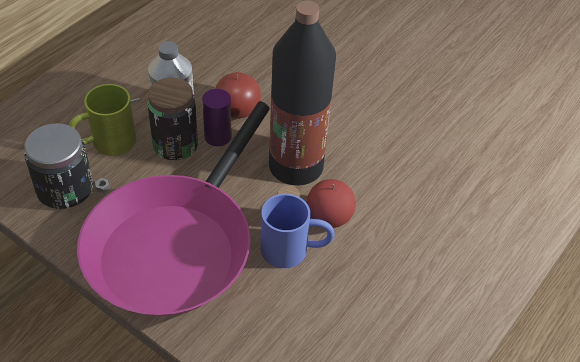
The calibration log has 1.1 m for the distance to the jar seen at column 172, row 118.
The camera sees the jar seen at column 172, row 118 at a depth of 1.1 m.
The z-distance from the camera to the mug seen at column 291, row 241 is 1.016 m.
